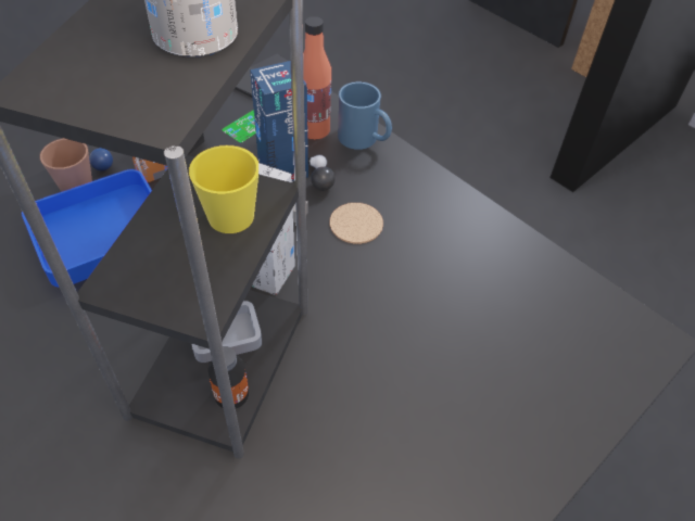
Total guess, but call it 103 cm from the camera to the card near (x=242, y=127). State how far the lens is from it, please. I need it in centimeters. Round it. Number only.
132
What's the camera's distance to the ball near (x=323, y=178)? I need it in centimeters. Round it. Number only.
119
